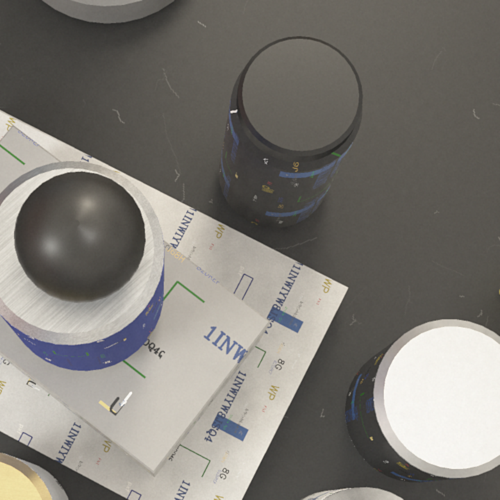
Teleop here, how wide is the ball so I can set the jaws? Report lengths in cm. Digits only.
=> 4.8
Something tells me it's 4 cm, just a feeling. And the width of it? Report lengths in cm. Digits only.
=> 4.8
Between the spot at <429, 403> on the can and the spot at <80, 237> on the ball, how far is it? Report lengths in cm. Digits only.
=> 22.5
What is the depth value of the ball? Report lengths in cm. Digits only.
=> 48.5
